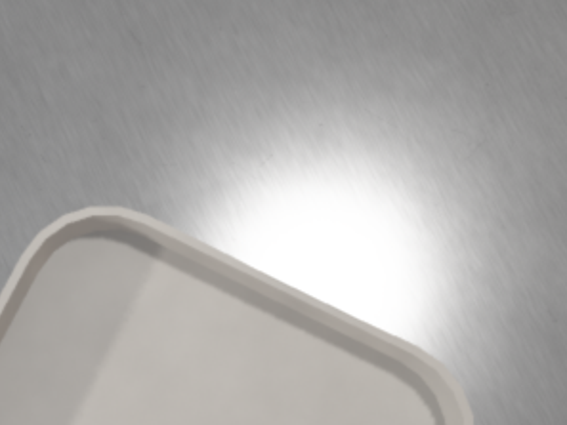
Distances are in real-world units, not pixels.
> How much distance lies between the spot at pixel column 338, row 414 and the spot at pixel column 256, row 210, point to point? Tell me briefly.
About 10.6 cm, straight-line.
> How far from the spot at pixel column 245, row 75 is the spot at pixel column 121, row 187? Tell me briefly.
Roughly 8.6 cm.
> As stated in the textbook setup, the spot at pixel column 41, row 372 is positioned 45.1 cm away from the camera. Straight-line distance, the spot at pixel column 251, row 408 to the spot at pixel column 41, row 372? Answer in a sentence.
It comes to 10 cm.
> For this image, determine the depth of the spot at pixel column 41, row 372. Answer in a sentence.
It's 45.1 cm away.
